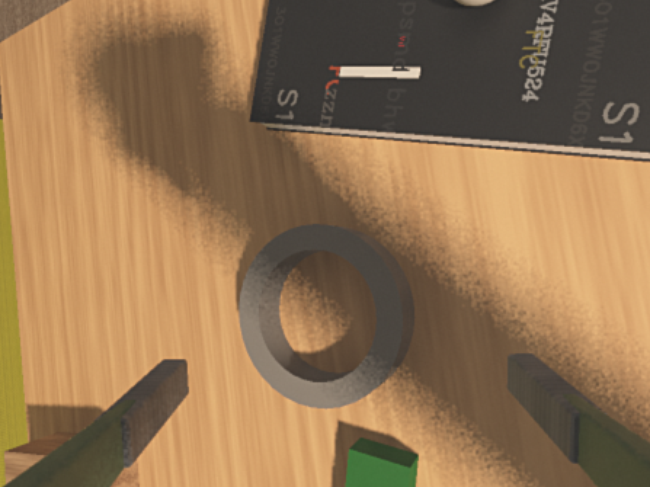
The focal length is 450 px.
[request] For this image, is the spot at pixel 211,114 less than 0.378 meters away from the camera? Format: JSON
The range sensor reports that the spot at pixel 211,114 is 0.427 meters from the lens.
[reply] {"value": false}
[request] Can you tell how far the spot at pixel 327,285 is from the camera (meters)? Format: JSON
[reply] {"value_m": 0.369}
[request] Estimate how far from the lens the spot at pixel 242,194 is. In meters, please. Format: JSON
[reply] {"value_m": 0.409}
